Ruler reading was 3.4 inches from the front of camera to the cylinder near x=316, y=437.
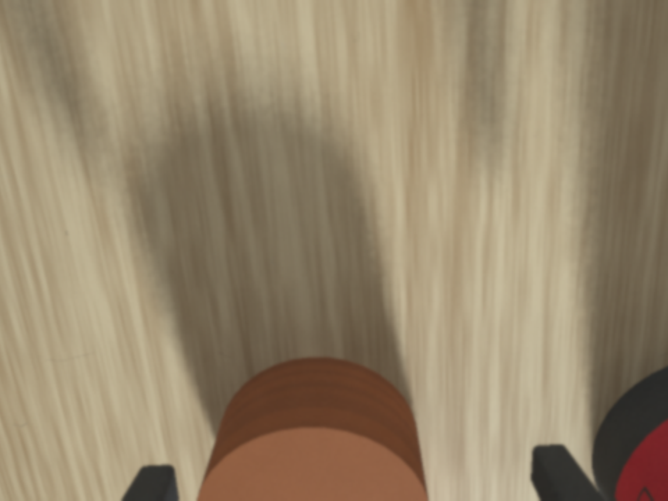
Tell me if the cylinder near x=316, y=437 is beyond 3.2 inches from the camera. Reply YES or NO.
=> YES
